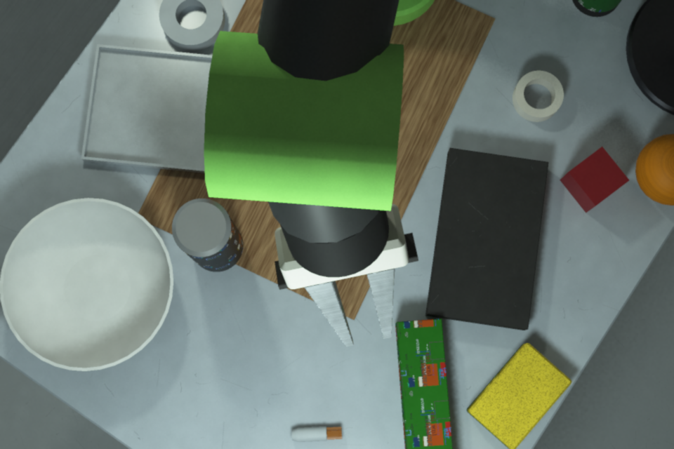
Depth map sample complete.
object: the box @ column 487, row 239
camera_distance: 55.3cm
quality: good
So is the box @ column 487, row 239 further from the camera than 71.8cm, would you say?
No
